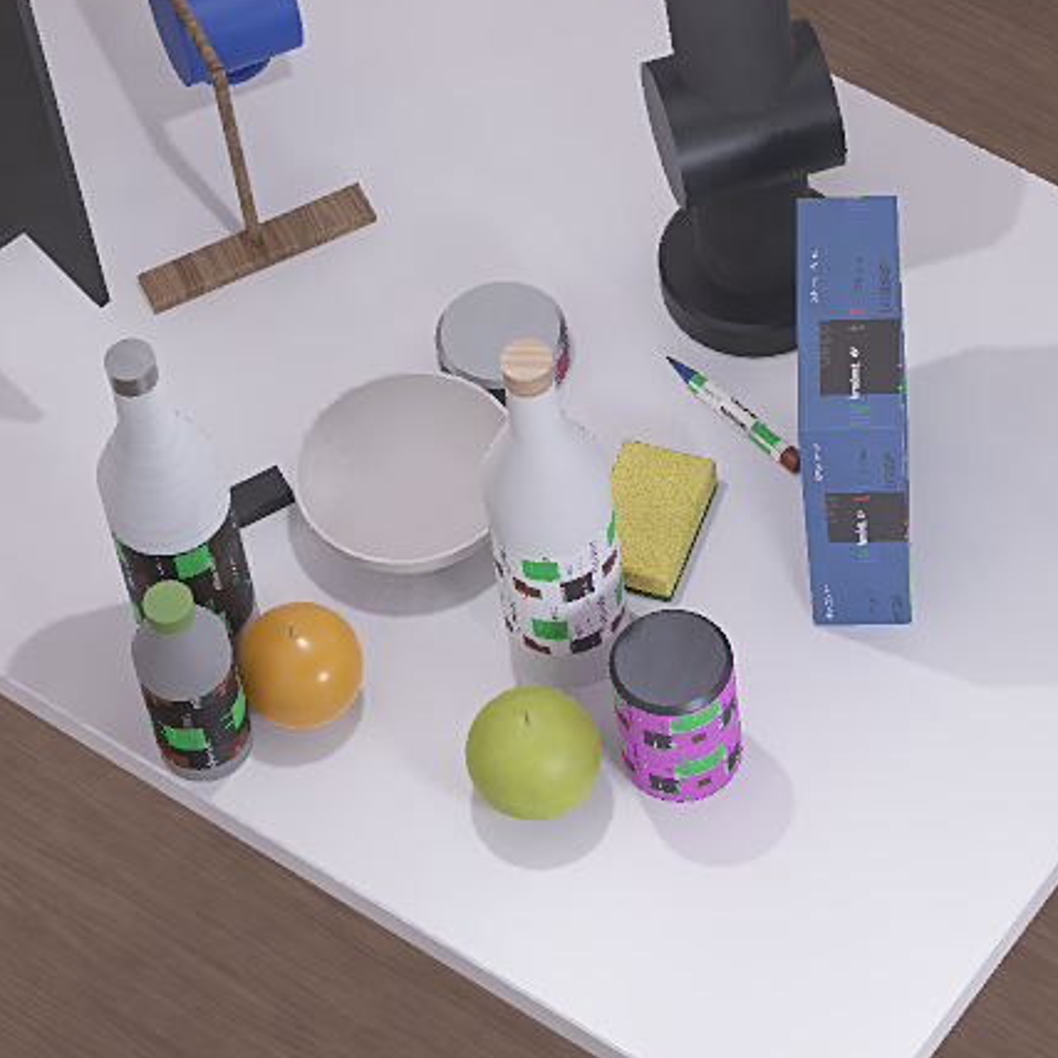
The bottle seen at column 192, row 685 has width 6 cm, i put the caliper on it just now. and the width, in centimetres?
6
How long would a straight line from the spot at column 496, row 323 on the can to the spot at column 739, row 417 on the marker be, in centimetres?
17
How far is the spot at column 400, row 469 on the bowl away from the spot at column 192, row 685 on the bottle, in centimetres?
28
